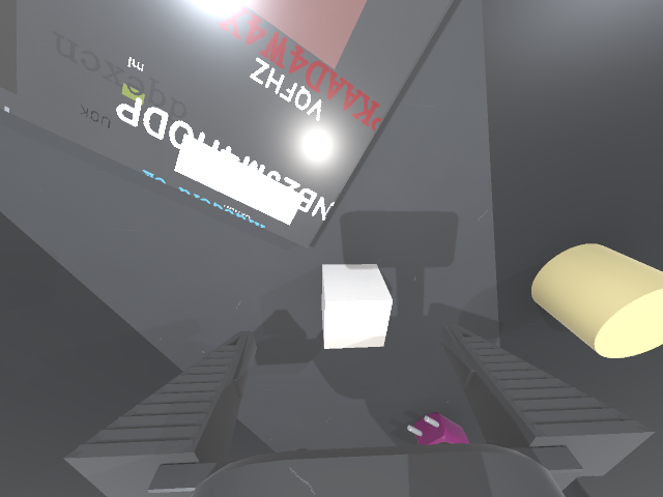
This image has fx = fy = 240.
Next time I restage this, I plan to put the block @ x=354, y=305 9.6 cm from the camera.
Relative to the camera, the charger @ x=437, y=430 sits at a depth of 21.8 cm.
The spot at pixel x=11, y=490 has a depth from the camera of 24.4 cm.
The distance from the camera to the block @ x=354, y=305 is 11.6 cm.
